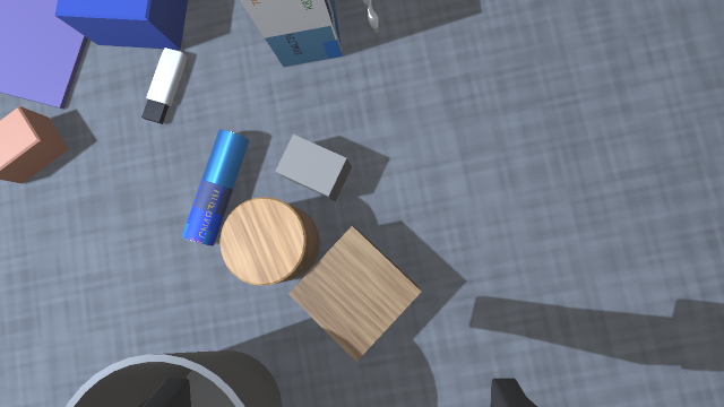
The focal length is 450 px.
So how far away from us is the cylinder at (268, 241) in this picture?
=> 22.6 cm
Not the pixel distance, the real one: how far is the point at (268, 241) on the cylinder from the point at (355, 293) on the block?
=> 5.1 cm
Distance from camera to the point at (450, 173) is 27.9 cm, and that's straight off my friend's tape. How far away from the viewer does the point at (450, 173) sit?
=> 27.9 cm
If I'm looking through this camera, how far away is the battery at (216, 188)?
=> 27.3 cm
